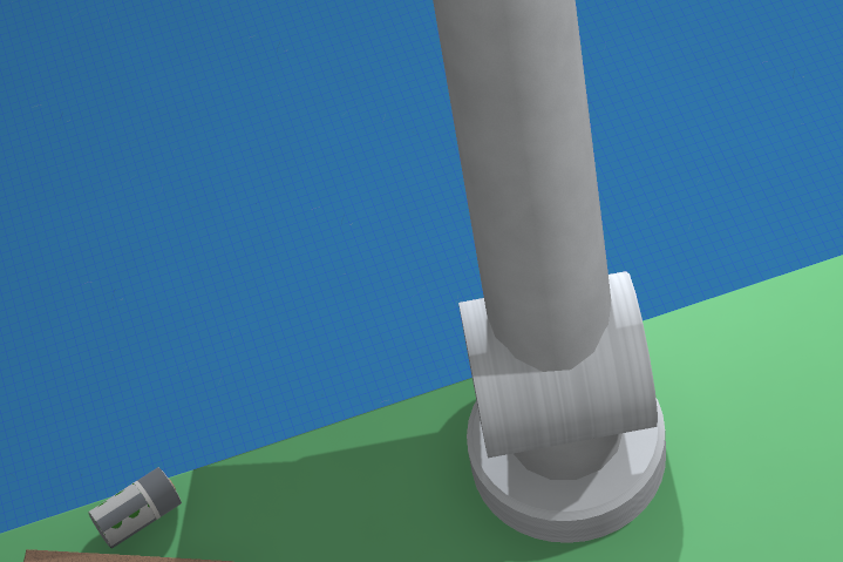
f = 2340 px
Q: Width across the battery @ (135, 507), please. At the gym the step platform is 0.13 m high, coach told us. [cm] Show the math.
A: Distance from the camera ≈ 139.0 cm
Endpoints: (124, 490), (147, 525)
Size in the image = √((147 - 124)² + (525 - 490)²) = 42 px
Actual size = distance from the camera × size in the image / focal length = 139.0 × 42 / 2340 = 2.5 cm
